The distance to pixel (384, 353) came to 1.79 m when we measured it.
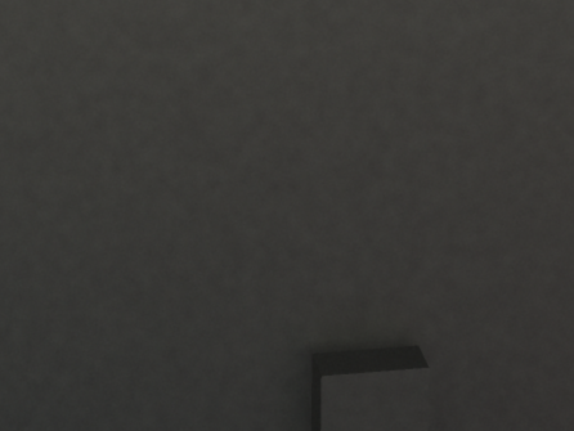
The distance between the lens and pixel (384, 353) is 1.79 m.
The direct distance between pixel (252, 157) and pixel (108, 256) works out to 0.1 m.
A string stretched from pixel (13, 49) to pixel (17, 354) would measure 0.18 m.
